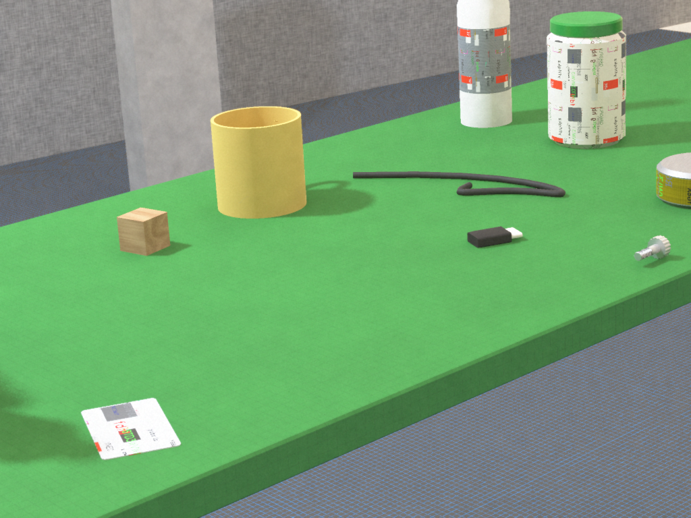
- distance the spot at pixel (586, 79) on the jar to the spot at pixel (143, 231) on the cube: 20.9 in.
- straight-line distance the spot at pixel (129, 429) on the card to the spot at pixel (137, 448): 1.3 in.
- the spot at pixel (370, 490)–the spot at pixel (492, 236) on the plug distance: 59.3 in.
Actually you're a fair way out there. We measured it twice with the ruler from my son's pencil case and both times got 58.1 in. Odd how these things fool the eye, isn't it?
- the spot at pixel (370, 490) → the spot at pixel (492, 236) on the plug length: 58.1 in.
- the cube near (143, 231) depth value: 56.4 in.
